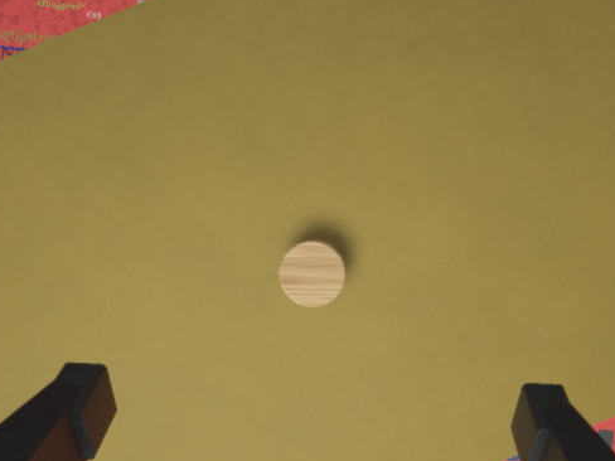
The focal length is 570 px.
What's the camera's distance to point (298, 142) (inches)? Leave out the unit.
17.5
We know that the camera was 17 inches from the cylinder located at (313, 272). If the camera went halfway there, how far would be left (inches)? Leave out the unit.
8.5
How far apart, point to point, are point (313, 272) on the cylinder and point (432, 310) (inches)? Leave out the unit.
4.1
